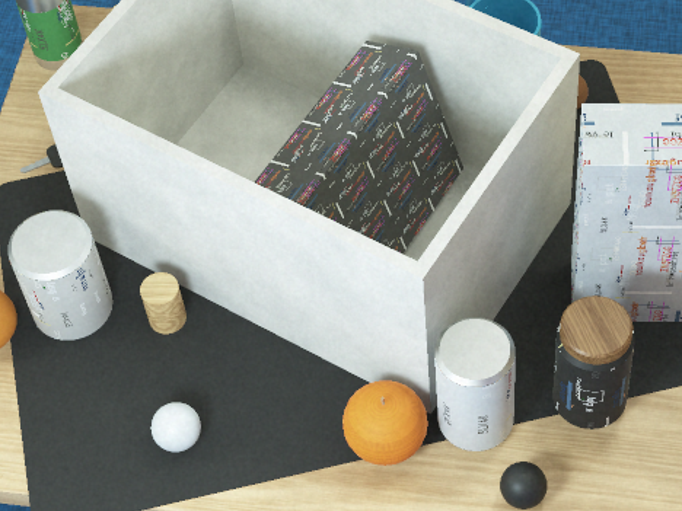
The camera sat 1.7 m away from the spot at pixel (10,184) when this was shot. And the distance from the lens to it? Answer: 1.7 m
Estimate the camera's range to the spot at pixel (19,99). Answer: 1.76 m
